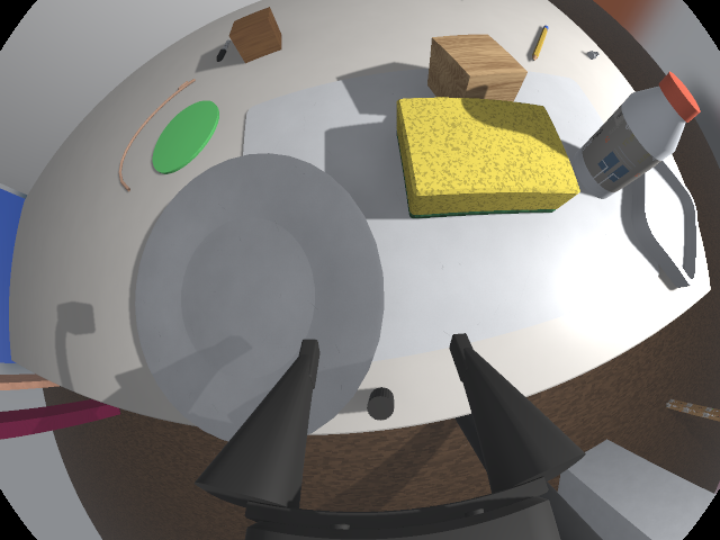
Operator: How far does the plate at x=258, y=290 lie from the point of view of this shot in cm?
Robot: 16.5 centimeters
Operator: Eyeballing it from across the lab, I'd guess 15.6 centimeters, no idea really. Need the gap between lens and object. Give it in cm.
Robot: 16.5 centimeters
